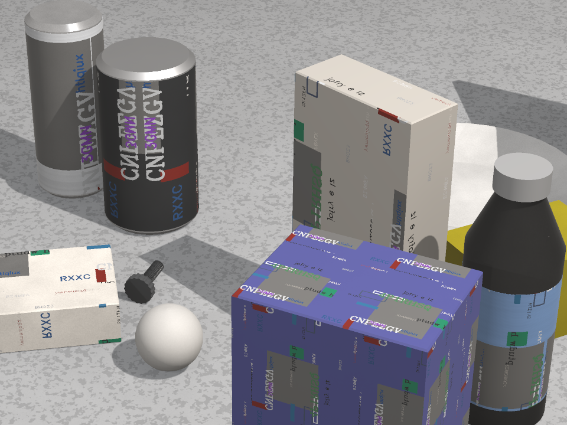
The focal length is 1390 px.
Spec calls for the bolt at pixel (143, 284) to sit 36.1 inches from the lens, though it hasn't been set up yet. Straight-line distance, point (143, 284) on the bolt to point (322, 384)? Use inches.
11.8 inches
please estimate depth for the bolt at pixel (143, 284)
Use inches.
34.4 inches
